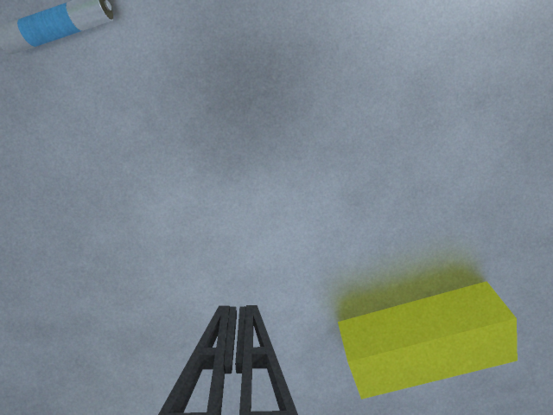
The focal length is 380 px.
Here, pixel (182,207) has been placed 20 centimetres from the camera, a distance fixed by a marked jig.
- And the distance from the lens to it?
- The depth is 20 centimetres.
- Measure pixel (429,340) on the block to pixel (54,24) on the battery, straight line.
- Straight line: 23.6 centimetres.
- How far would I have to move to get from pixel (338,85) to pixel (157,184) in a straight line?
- I get 10.1 centimetres.
